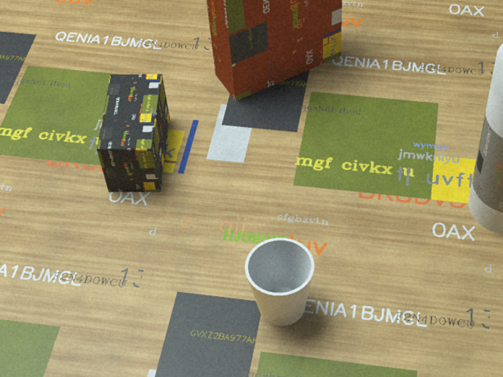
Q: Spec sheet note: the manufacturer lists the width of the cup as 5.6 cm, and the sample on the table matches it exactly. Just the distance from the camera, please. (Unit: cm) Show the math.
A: Actual size ~ 5.6 cm, as given
Endpoints: (245, 273), (309, 288)
Apparent size = sqrt((309 - 245)**2 + (288 - 273)**2) = 66 px
Focal length ~ 960 px
Depth = focal length * actual size / apparent size = 960 * 5.6 / 66 = 81.5 cm
